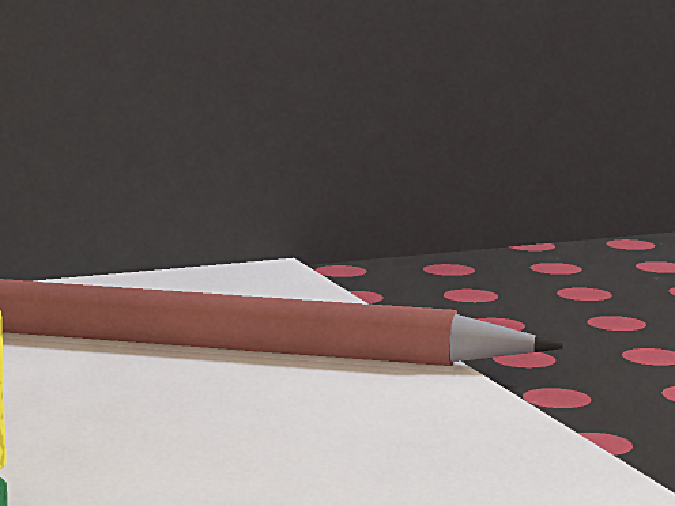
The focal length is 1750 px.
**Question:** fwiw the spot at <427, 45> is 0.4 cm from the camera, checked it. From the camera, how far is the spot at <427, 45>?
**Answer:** It looks closer to 0.396 m, so I'd double-check that 0.4 cm.

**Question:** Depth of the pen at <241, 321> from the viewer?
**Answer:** 0.31 m.

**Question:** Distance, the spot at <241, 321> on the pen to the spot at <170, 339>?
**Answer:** 0.014 m.

